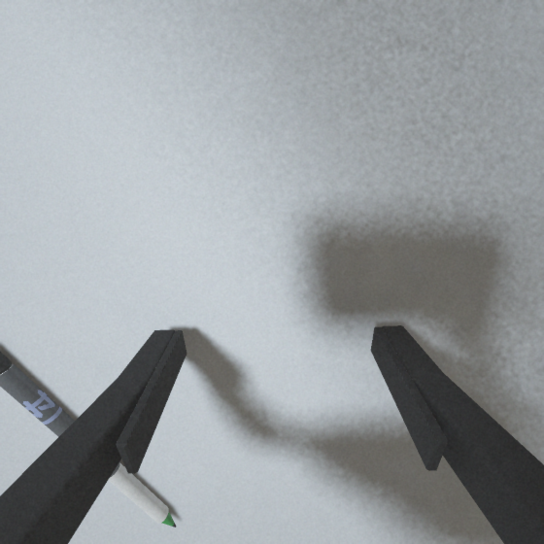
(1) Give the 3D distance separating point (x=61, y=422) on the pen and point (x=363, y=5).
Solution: 17.1 centimetres
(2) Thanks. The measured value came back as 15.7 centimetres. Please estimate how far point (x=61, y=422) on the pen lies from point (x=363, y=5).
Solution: 15.7 centimetres
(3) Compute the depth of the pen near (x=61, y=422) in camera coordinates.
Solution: 10.3 centimetres
